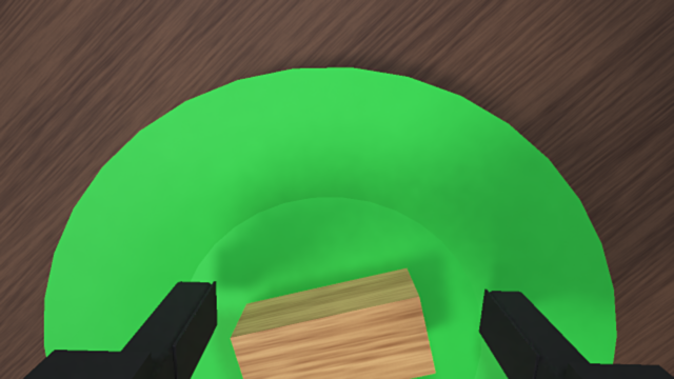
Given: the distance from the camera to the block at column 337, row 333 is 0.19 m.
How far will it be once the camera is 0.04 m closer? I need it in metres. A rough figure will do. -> 0.15 m.
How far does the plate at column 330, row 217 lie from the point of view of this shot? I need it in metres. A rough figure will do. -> 0.21 m.
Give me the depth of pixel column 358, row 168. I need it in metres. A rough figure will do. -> 0.2 m.
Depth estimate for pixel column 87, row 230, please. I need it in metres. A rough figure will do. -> 0.2 m.
